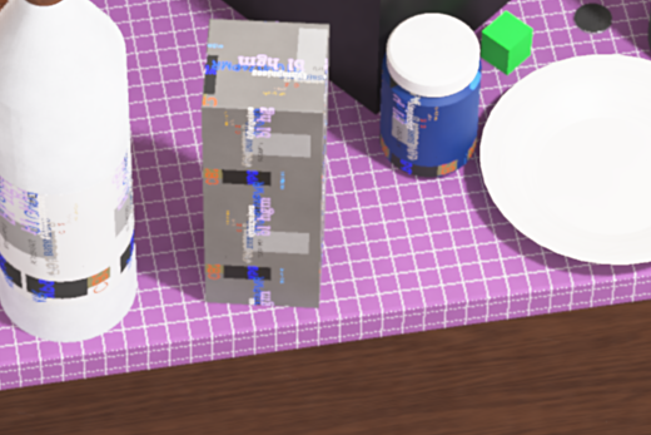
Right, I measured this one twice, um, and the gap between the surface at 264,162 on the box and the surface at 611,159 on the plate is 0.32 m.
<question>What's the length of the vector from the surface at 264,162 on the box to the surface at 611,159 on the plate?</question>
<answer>0.32 m</answer>
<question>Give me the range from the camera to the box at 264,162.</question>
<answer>2.51 m</answer>
